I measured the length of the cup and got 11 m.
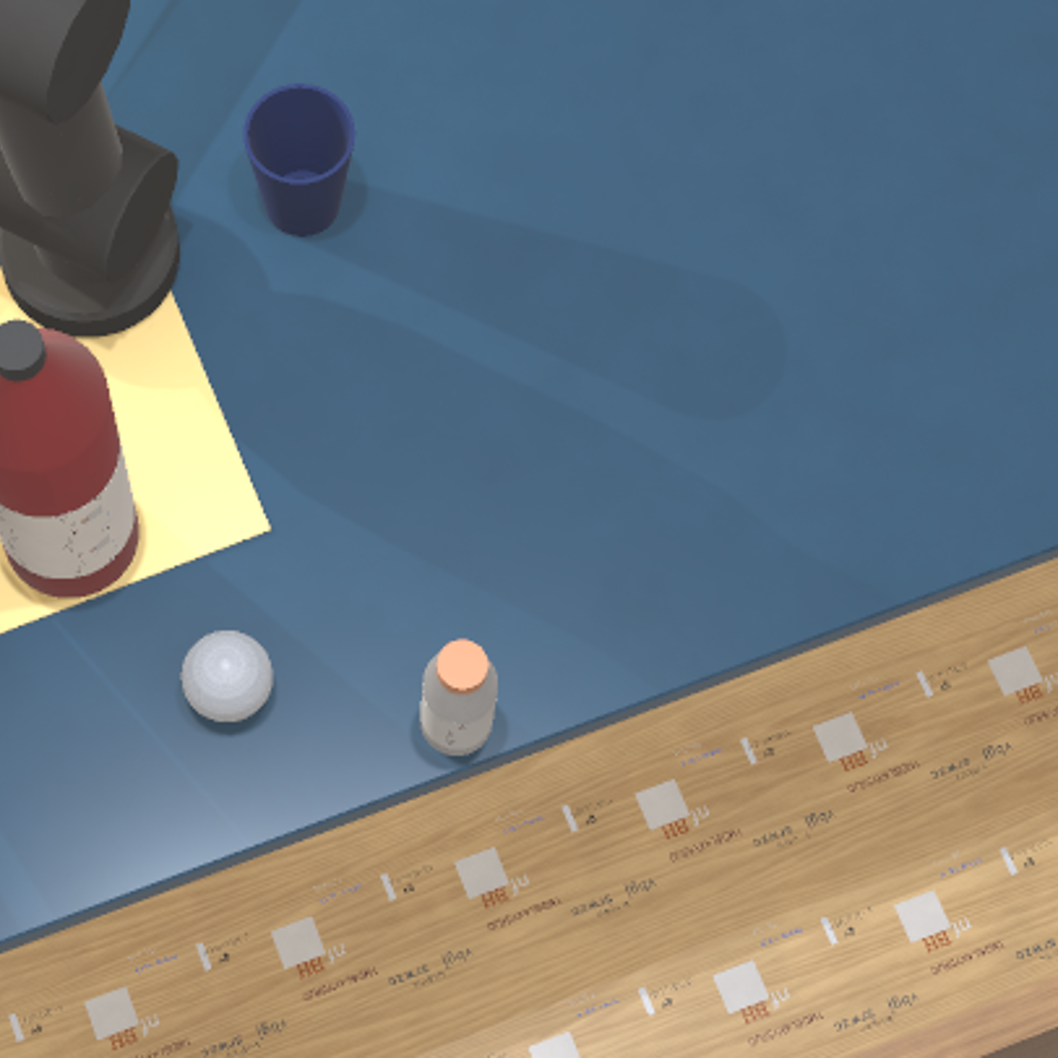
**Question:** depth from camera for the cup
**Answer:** 189 cm

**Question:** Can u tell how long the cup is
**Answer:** About 11 cm, going by the photo. Is 11 m a typo?

